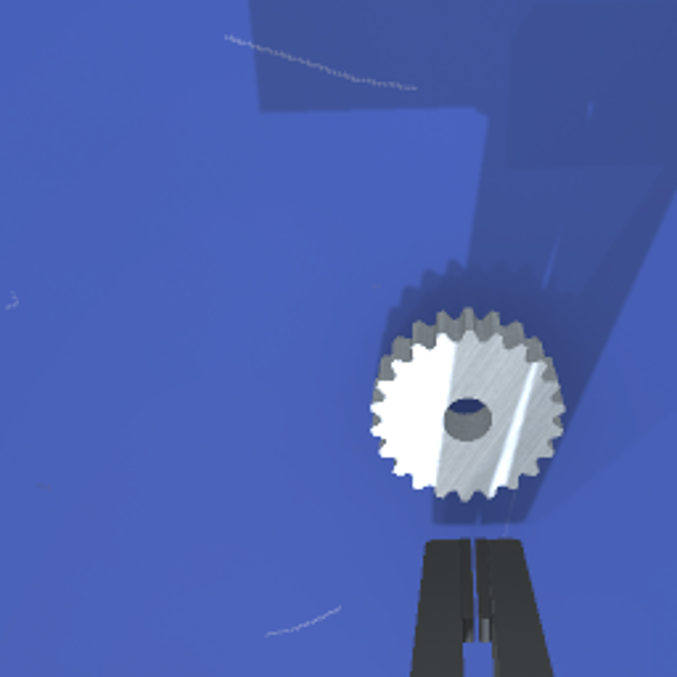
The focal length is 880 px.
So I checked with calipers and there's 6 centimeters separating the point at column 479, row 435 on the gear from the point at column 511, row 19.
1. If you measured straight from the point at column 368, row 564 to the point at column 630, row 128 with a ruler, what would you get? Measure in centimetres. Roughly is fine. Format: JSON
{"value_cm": 9}
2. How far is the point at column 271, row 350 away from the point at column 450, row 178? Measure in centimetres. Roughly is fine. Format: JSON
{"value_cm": 4}
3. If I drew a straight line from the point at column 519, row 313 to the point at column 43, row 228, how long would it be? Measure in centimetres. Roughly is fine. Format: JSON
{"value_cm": 7}
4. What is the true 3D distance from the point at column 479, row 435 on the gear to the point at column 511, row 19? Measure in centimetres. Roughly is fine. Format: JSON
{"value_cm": 6}
